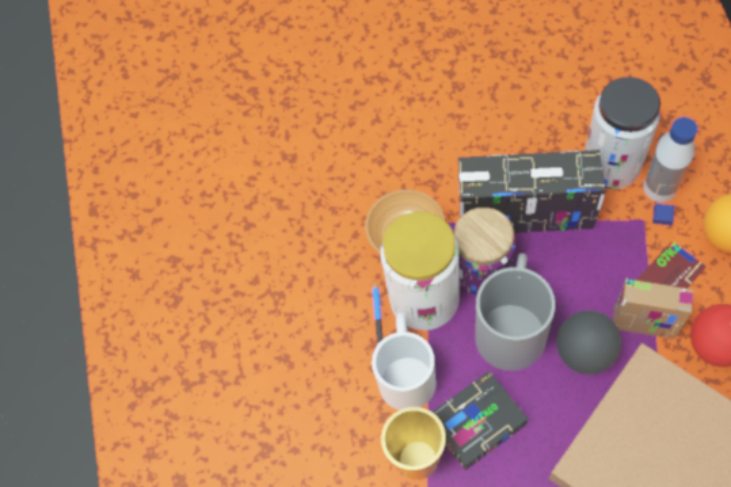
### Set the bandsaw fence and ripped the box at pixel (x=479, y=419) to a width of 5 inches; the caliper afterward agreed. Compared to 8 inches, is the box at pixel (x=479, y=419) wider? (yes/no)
no

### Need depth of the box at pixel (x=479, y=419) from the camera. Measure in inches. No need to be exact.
53 inches.

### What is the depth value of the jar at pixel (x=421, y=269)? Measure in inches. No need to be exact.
It's 49 inches away.

